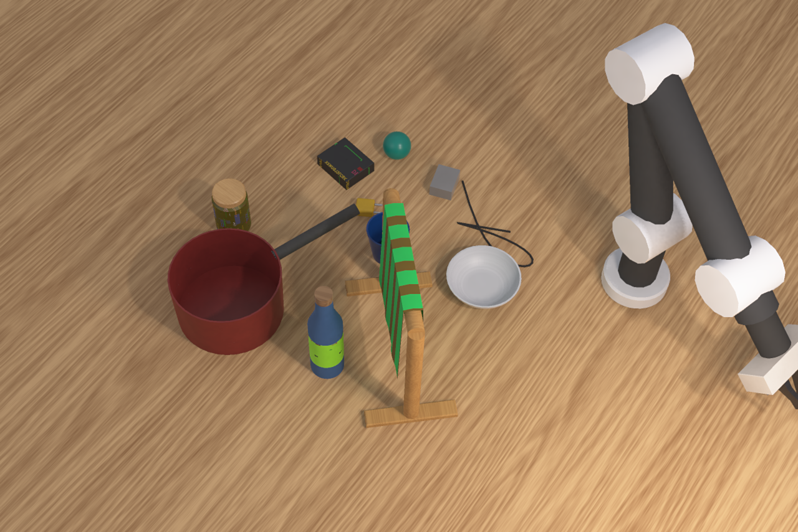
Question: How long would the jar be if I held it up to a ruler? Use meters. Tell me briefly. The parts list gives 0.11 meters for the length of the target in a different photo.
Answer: That's around 0.09 meters.

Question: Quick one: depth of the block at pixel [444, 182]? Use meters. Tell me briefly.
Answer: The camera is 2.35 meters from the block at pixel [444, 182].

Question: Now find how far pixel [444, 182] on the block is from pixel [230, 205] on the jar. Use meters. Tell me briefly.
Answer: It's about 0.43 meters.

